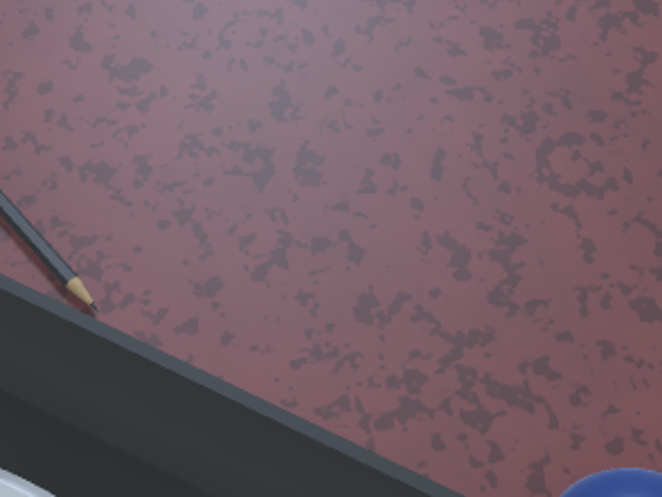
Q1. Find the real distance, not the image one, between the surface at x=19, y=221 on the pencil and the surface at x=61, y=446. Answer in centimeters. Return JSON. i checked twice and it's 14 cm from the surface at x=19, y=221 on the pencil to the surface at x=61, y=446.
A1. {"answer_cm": 14}

